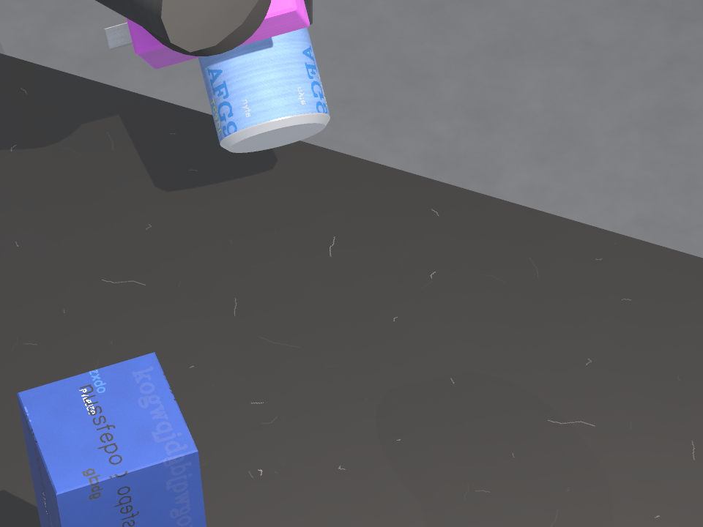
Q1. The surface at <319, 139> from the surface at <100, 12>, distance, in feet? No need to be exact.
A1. 1 ft.

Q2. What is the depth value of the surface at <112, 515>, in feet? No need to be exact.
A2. 4 ft.

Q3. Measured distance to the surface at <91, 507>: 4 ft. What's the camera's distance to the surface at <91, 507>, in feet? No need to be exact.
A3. 4 ft.

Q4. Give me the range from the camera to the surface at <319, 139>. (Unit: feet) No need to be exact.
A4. 8 ft.

